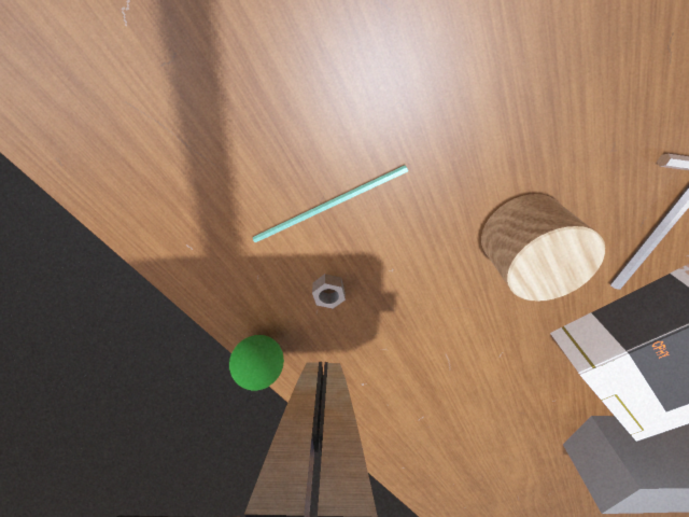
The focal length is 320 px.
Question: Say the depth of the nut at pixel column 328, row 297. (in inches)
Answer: Roughly 7.1 in.

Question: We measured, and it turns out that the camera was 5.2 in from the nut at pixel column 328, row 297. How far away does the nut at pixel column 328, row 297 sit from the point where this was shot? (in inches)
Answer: It's 5.2 in away.

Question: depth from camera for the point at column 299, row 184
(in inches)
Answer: Depth: 4.2 in.

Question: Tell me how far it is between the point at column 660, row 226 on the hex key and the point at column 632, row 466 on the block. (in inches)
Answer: I get 5.9 in.

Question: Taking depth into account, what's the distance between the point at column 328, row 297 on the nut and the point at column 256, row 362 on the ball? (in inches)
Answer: Straight line: 1.5 in.

